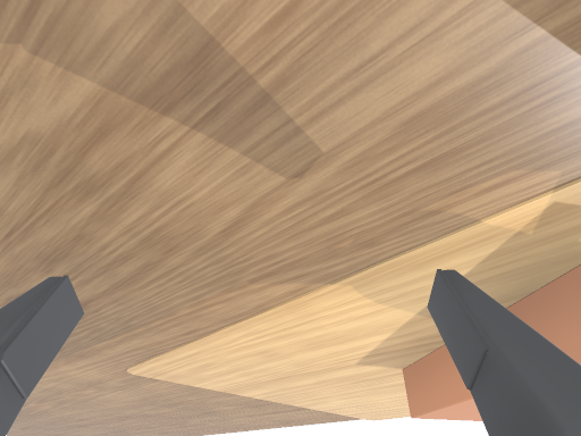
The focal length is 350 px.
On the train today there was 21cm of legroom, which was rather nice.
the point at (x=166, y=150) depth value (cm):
10
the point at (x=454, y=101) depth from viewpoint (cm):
9
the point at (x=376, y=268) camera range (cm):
16
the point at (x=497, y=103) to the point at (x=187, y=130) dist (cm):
8
